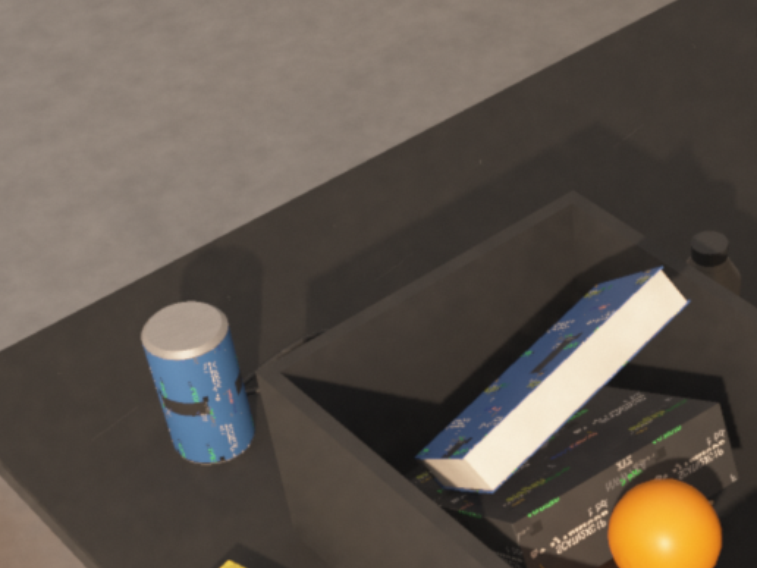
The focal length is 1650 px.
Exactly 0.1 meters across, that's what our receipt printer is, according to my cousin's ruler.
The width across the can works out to 0.064 meters.
